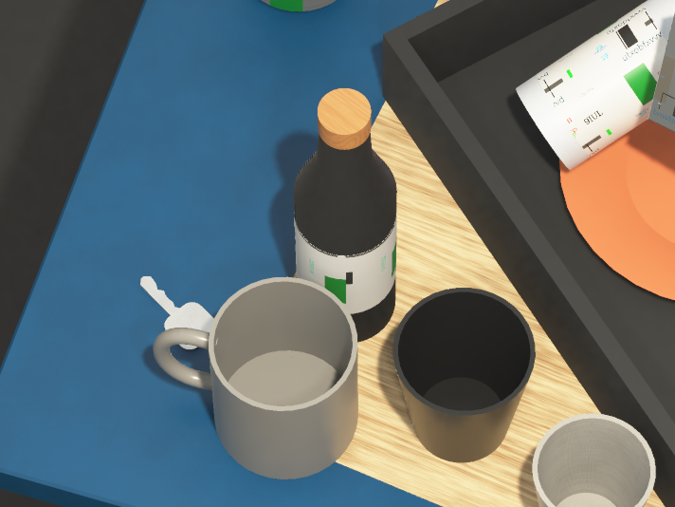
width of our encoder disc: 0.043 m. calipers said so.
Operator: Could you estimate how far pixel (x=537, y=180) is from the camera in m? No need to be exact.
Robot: 2.4 m
